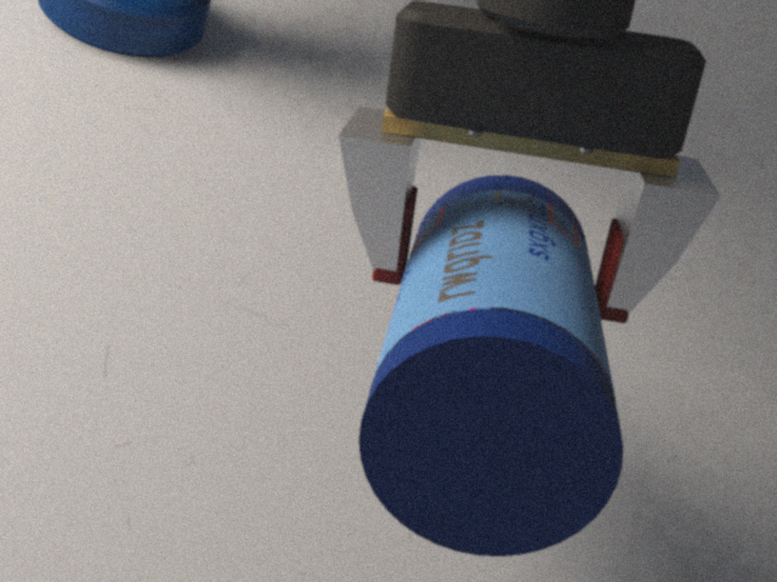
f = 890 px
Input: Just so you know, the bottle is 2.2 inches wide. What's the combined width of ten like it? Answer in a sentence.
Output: Going by the figure you gave, it's 22 inches.
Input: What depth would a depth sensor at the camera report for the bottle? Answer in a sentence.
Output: It's 7.3 inches away.
